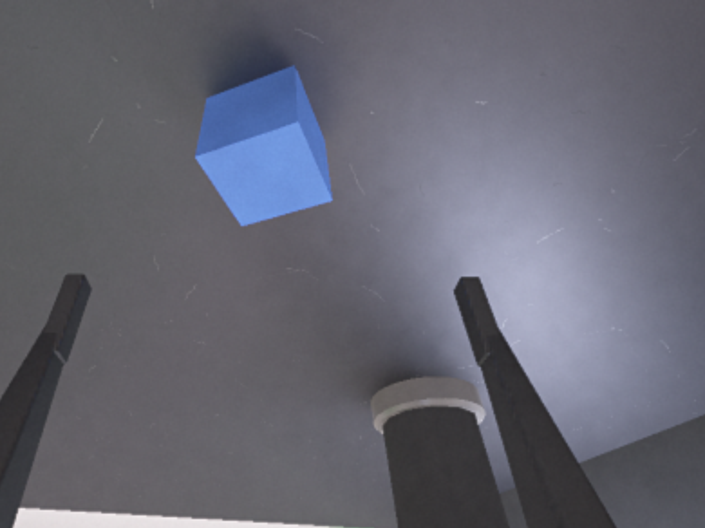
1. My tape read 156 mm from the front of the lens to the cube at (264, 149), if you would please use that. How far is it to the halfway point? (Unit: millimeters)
78 mm
